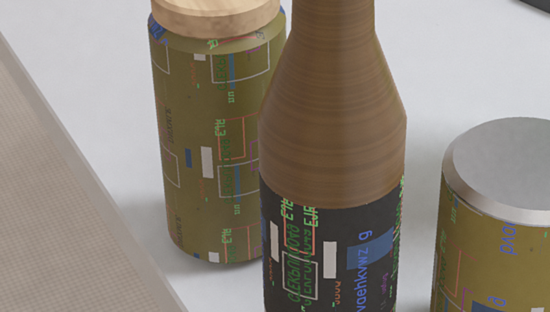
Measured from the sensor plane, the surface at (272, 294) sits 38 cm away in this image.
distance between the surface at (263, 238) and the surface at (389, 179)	5 cm
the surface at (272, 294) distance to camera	38 cm
